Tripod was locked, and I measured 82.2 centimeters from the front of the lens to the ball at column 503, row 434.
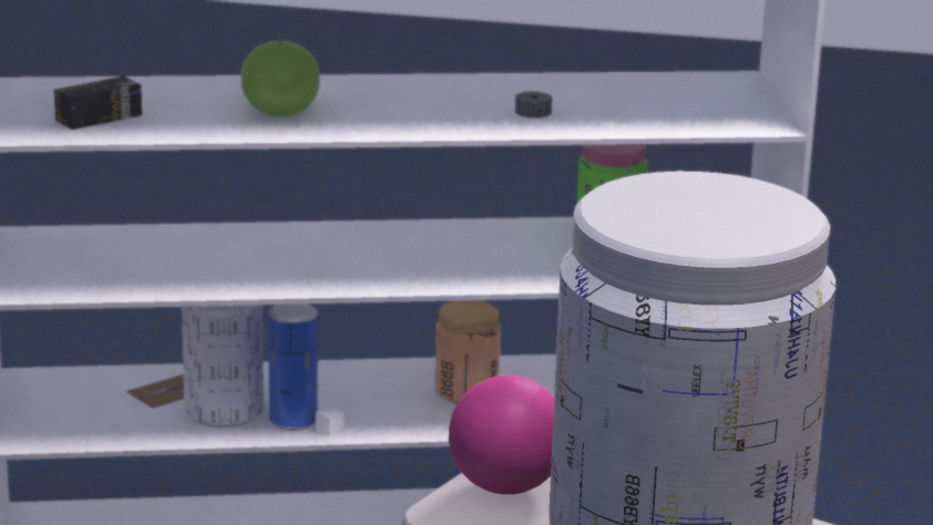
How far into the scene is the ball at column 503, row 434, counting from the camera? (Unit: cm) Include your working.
Distance from the camera = 82.2 cm (from the question)
No estimate is needed, so the answer is 82.2 cm.
